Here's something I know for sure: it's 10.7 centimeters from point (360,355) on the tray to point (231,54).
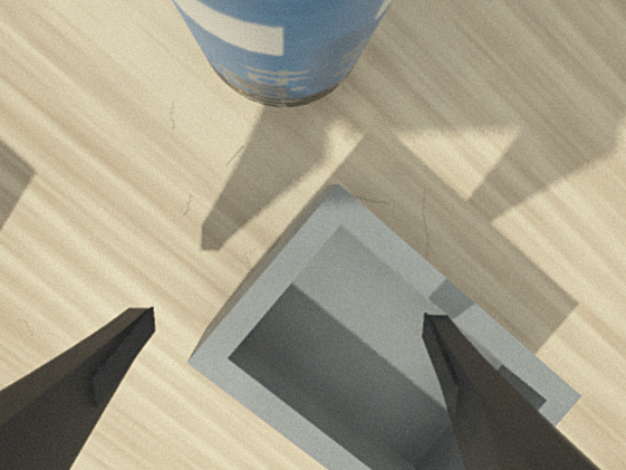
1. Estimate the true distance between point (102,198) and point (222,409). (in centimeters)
I get 8.2 centimeters.
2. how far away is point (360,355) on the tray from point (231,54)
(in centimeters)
It comes to 10.7 centimeters.
